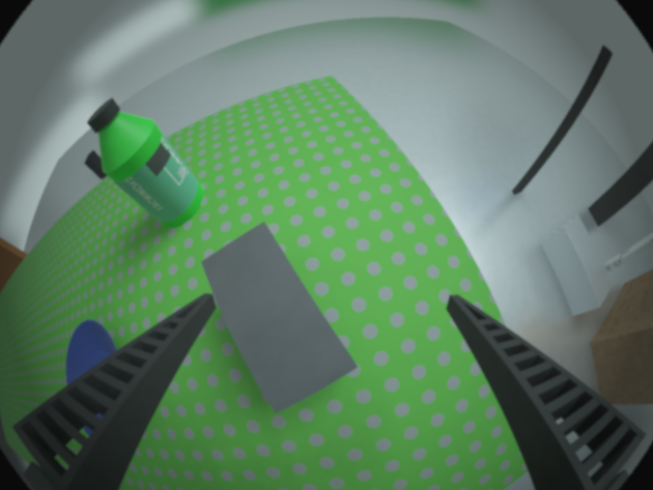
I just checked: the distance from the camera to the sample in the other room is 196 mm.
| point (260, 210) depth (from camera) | 224 mm |
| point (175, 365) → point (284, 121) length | 299 mm |
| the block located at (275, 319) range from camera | 122 mm |
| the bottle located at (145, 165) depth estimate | 151 mm |
